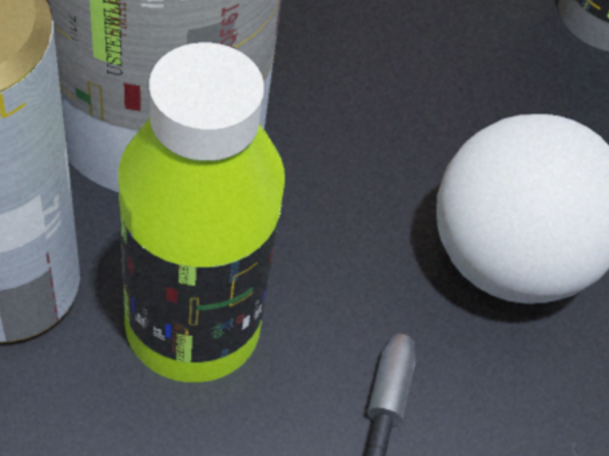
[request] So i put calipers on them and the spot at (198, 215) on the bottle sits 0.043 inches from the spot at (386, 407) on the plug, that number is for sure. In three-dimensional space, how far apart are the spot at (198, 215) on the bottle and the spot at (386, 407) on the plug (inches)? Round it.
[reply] That 0.043 inches doesn't fit this picture. I'd estimate 4 inches.
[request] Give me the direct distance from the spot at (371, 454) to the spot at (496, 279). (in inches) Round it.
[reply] Approximately 3 inches.
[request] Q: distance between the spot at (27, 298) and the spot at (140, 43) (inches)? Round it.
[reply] Approximately 4 inches.
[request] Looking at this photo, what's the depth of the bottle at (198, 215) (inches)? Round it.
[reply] Approximately 12 inches.
